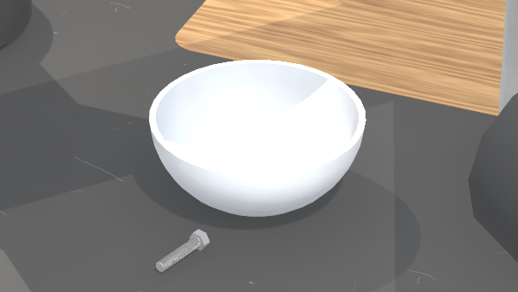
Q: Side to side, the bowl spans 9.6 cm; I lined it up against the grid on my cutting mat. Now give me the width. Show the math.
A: Real size = 9.6 cm (given)
So the width is 9.6 cm.
